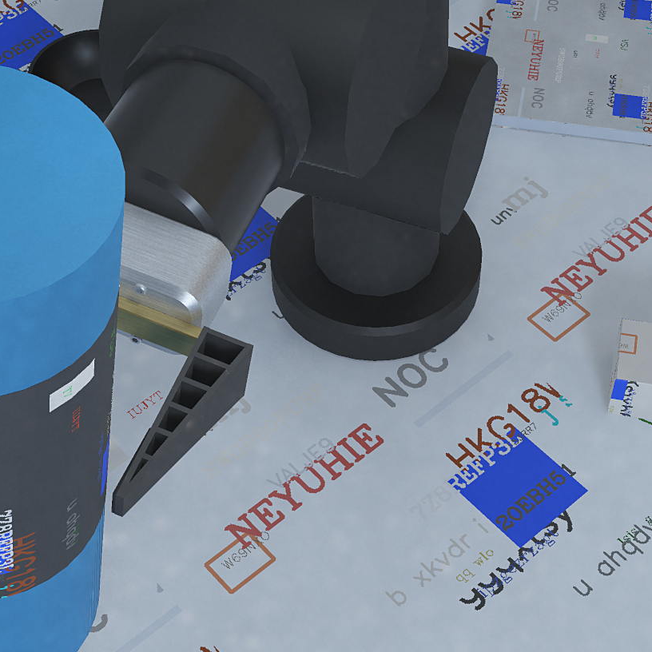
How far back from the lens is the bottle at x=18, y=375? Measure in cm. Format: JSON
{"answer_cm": 38.8}
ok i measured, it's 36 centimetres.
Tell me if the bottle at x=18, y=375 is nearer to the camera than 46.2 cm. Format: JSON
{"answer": true}
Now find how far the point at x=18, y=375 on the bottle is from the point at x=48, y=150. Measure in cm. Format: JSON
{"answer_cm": 5.7}
